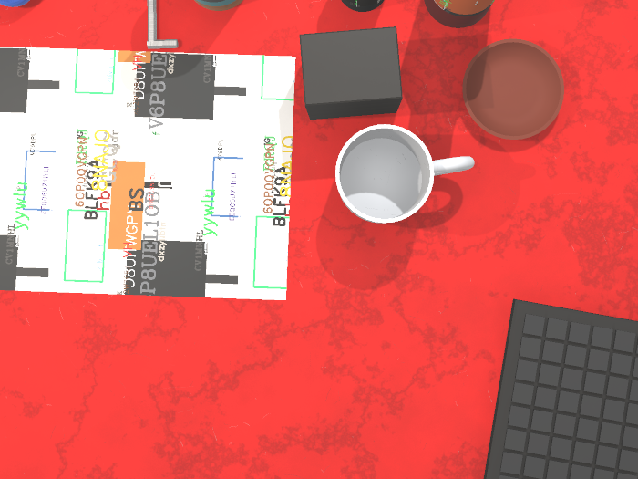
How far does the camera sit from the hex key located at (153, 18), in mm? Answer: 704
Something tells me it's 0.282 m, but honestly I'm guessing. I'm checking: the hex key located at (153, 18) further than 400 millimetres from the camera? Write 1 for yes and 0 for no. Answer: 1
